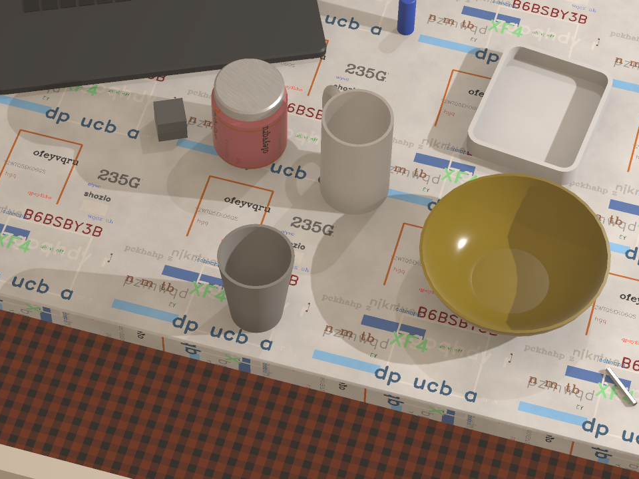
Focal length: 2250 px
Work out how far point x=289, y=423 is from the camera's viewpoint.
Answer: roughly 9.3 ft
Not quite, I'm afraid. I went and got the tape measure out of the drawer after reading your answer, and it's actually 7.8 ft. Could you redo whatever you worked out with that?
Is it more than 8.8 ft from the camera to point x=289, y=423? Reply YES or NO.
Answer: NO
